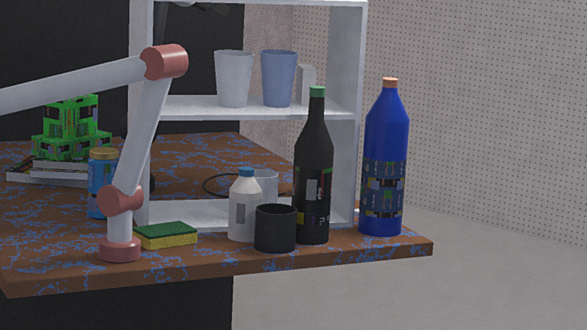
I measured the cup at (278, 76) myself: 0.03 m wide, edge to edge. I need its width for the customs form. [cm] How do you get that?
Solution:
True size ≈ 3.0 cm, as given
No estimate is needed, so the answer is 3.0 cm.
